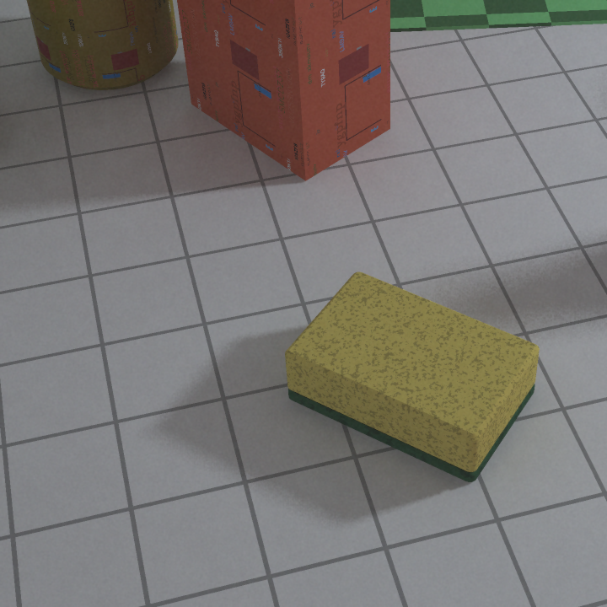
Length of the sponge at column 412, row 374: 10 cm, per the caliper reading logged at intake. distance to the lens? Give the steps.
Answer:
True size = 10.0 cm, as given
Edge pixels: (309, 323), (515, 419)
Size in pixels = √((515 − 309)² + (419 − 323)²) = 227 px
Focal length ≈ 1260 px
Depth = focal length × true size ÷ size in pixels = 1260 × 10.0 ÷ 227 = 55.5 cm
